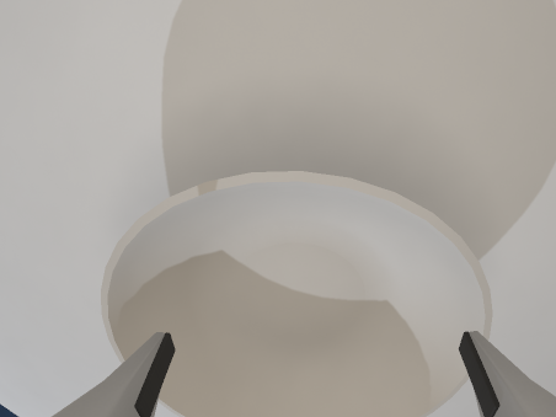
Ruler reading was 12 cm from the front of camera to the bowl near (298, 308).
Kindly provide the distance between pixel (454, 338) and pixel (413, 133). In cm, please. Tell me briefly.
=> 6.3 cm
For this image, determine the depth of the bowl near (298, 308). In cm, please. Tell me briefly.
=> It's 12 cm away.
